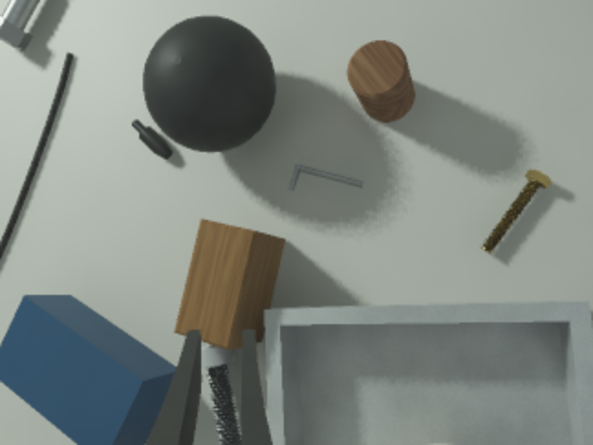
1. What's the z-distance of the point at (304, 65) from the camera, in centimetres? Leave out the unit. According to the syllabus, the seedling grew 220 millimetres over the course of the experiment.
29.5
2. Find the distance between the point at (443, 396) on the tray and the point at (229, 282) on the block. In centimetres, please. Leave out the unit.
10.9
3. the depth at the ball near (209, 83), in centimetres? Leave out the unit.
23.9
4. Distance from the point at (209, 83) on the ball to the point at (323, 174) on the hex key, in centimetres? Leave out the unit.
7.7
